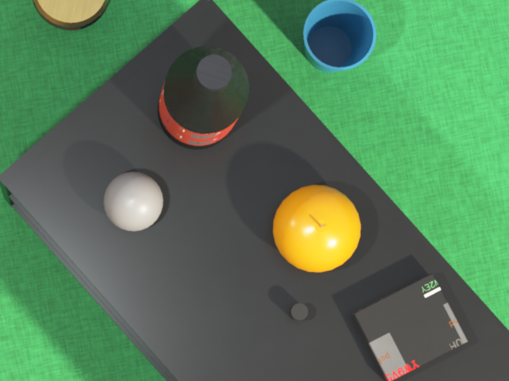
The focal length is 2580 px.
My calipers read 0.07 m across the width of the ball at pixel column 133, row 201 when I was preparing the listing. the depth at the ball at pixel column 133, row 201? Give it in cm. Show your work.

Physical size ≈ 7.0 cm (your figure)
Endpoints: (110, 182), (155, 220)
Size in the image = √((155 - 110)² + (220 - 182)²) = 59 px
Depth = focal length × physical size / size in the image = 2580 × 7.0 / 59 = 306.1 cm
